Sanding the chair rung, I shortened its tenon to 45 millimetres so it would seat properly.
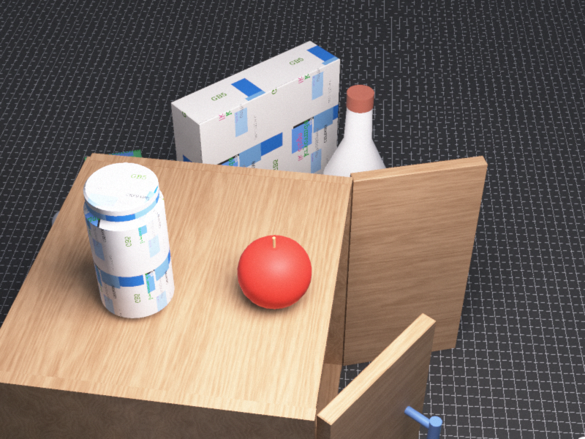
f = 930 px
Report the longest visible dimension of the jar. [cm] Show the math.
Depth ≈ 76.0 cm
Edge pixels: (115, 163), (145, 316)
Apparent span = √((145 - 115)² + (316 - 163)²) = 156 px
Physical span = depth · apparent span / focal length = 76.0 · 156 / 930 = 12.7 cm
